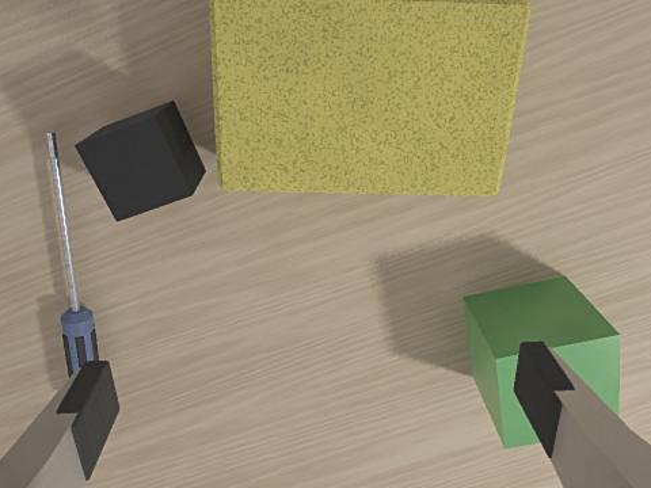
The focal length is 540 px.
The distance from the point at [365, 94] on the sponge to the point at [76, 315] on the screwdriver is 0.158 m.
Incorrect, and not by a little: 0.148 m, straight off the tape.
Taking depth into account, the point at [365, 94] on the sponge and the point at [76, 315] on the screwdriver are 0.148 m apart.
